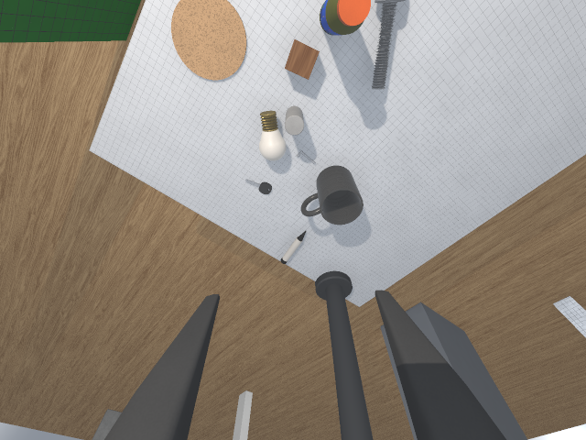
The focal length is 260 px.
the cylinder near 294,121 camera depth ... 37.7 centimetres
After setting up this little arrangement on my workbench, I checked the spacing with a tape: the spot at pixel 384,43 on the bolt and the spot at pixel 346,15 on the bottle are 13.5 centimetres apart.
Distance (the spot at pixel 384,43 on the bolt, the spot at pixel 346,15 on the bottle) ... 13.5 centimetres
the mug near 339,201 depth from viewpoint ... 50.7 centimetres
